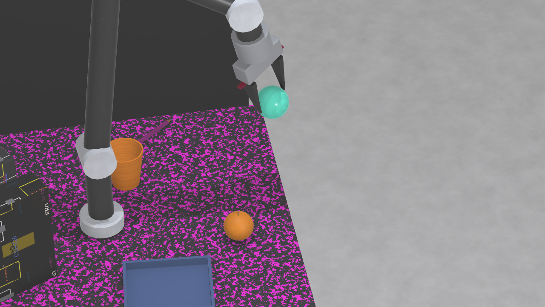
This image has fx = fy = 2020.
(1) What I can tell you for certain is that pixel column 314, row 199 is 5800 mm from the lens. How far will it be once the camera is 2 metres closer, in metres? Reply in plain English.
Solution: It works out to 3.8 metres.
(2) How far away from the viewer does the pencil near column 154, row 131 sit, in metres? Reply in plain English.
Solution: That's 4.77 metres.
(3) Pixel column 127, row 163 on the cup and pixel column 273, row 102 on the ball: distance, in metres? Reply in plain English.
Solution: It comes to 0.38 metres.
